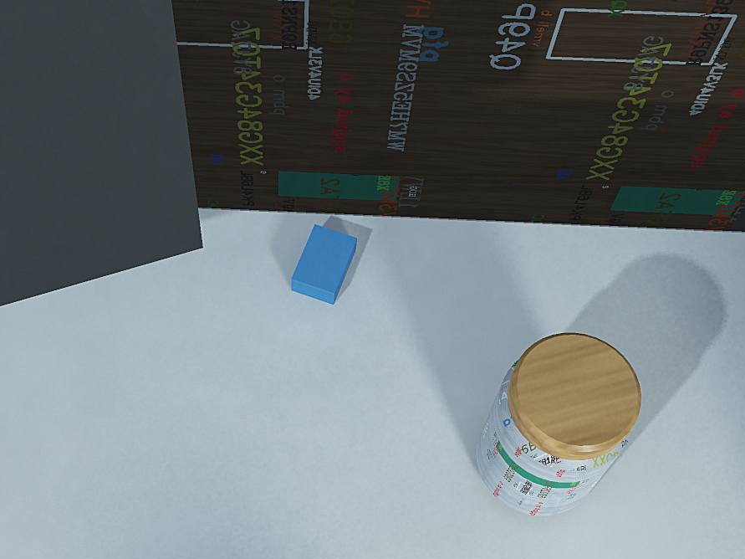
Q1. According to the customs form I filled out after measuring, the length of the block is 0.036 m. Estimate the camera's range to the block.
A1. 0.589 m

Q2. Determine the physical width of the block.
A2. 0.024 m

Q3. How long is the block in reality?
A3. 0.036 m

